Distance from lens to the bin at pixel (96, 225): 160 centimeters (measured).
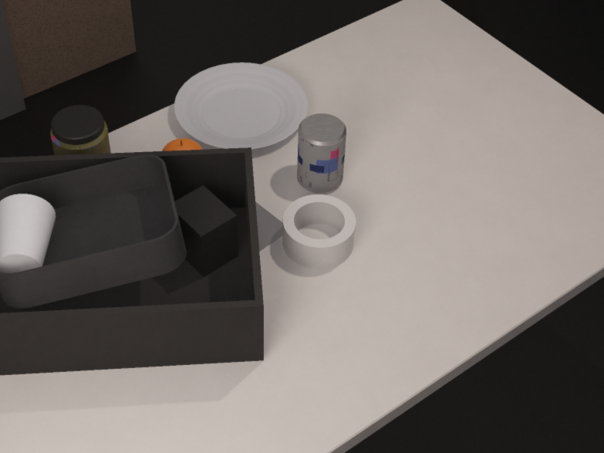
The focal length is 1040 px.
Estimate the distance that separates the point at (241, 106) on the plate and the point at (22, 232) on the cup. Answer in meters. about 0.58 m
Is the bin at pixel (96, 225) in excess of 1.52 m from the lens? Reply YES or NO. YES
